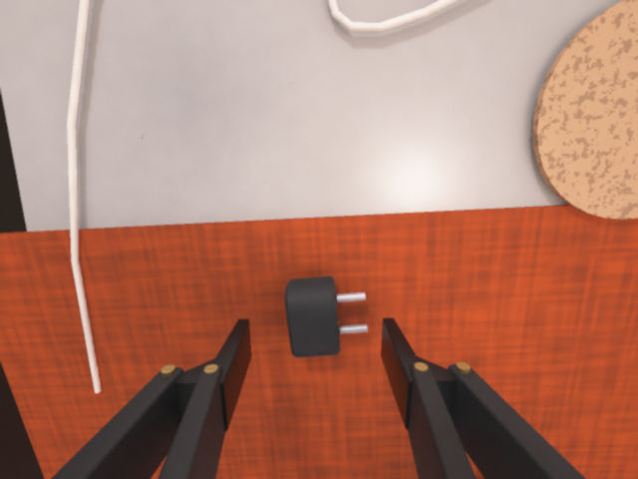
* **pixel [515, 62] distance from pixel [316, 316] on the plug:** 0.155 m.
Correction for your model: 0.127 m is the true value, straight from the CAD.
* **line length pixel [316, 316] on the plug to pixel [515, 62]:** 0.127 m.
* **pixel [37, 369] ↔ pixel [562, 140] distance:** 0.267 m.
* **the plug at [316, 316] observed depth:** 0.129 m.
